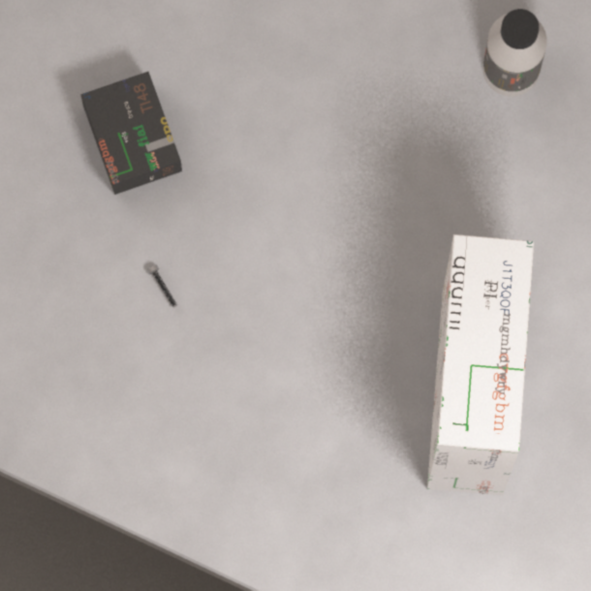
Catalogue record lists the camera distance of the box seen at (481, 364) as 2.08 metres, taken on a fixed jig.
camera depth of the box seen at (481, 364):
2.08 metres
